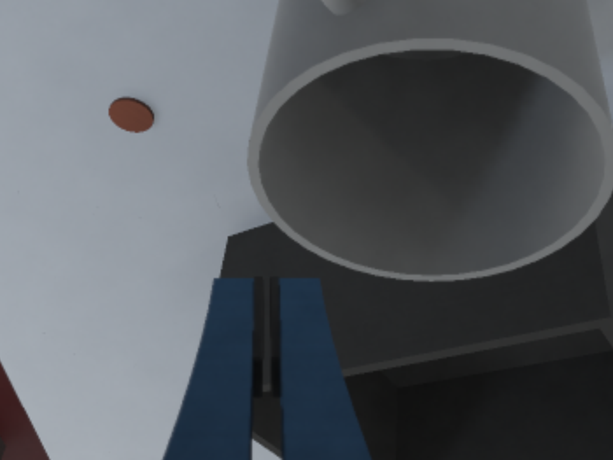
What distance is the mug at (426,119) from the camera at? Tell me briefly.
I'd estimate 27.4 cm.
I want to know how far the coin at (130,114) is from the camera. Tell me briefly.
That's 33.6 cm.
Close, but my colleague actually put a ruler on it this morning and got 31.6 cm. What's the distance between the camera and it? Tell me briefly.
31.6 cm, as you mentioned.
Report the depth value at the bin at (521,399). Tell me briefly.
The camera is 43.1 cm from the bin at (521,399).
